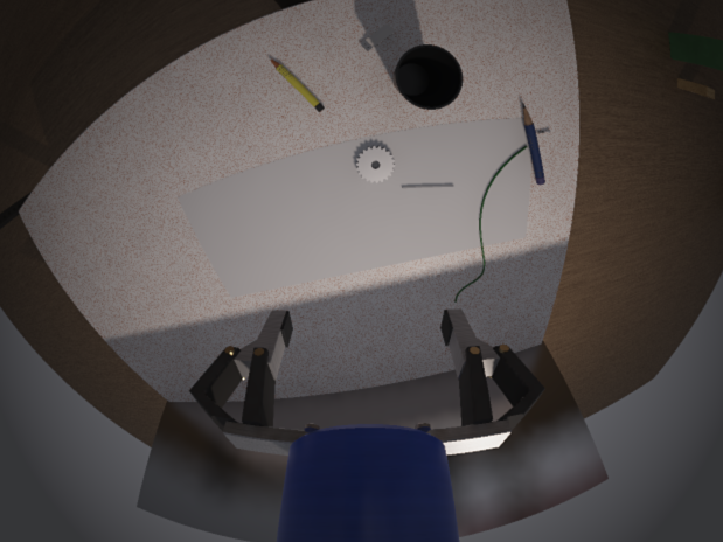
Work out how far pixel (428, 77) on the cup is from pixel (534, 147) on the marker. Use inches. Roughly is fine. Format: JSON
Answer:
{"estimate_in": 8}
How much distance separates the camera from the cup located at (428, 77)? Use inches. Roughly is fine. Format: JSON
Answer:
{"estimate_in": 12}
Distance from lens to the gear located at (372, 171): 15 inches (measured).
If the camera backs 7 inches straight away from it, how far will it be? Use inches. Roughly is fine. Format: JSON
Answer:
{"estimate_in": 22}
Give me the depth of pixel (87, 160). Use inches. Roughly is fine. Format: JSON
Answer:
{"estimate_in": 13}
